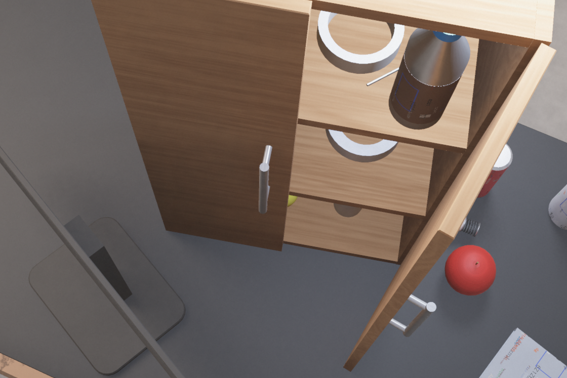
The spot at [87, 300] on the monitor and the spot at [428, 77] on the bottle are 74 cm apart.
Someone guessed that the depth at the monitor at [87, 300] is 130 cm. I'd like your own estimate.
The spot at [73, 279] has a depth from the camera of 133 cm.
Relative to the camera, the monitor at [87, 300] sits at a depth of 132 cm.
